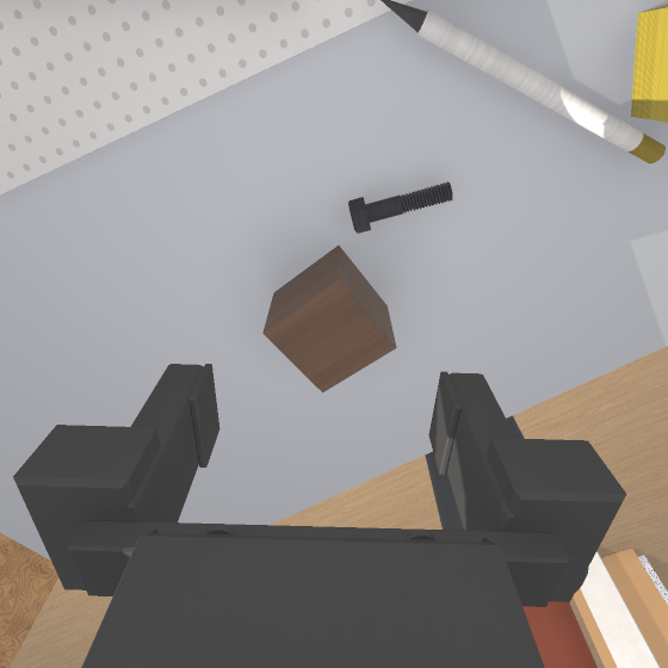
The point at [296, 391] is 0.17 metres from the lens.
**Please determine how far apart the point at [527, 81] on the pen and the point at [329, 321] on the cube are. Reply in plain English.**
It comes to 0.079 metres.

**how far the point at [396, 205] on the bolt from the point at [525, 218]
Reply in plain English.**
I get 0.042 metres.

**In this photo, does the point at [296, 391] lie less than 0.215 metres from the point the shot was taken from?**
yep

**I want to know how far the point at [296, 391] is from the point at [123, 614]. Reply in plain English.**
Straight line: 0.128 metres.

